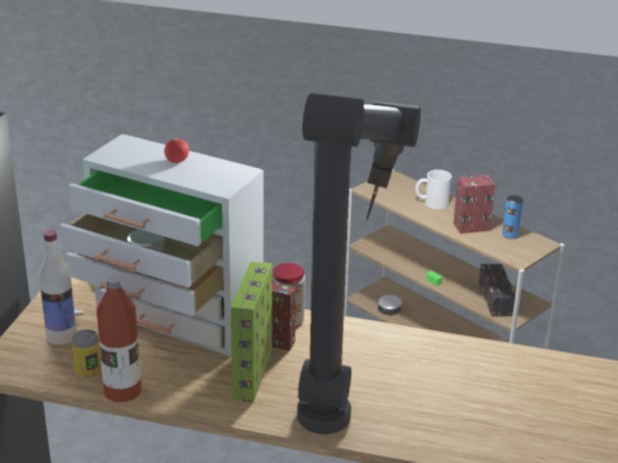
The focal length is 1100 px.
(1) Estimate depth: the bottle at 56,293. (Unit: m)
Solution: 2.66 meters
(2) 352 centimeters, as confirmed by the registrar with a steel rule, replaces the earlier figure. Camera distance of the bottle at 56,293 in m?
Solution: 3.52 meters
